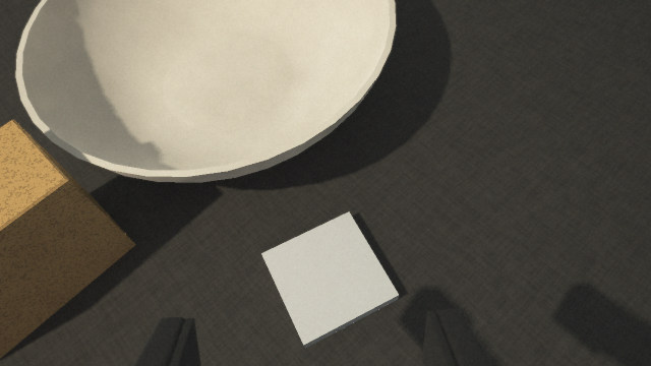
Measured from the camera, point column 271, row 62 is 10.9 inches away.
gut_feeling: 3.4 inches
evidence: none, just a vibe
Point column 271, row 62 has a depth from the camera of 10.9 inches.
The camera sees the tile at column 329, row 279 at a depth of 8 inches.
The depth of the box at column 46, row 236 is 7.1 inches.
